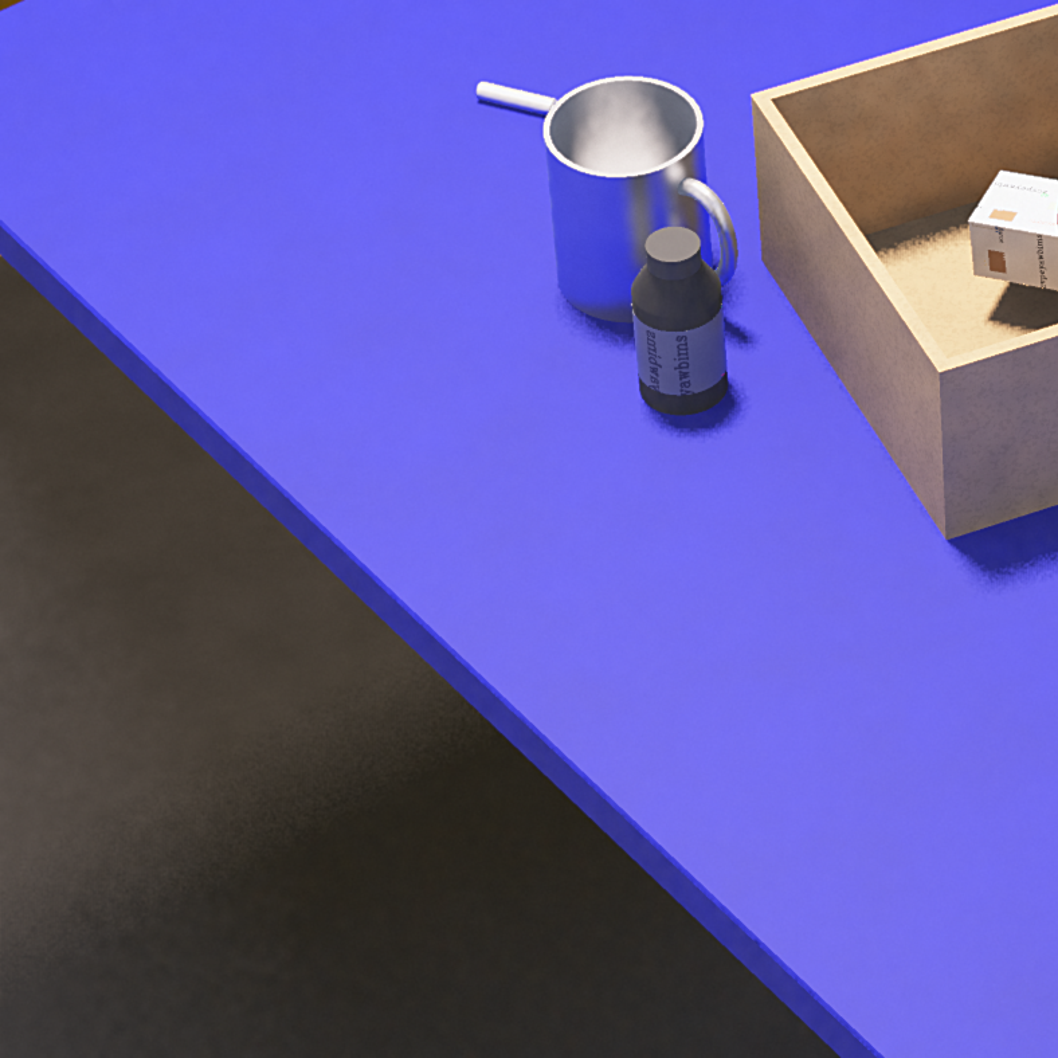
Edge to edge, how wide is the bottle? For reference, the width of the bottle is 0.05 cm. That 0.05 cm doesn't fit this picture. I'd estimate 0.05m.
